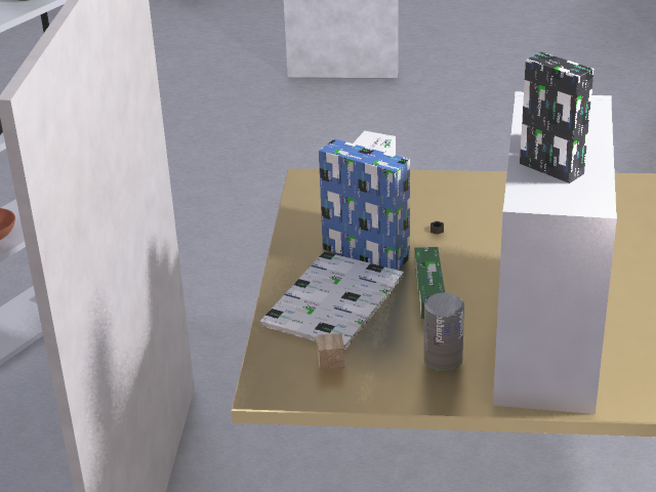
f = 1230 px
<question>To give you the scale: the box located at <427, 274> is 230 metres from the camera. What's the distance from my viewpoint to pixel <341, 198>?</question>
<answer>2.31 metres</answer>
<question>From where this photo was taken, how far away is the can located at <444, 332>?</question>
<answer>2.02 metres</answer>
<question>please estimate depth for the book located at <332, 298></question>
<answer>2.24 metres</answer>
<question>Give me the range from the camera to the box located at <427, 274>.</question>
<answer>230 metres can't be right. It looks like about 2.26 metres.</answer>
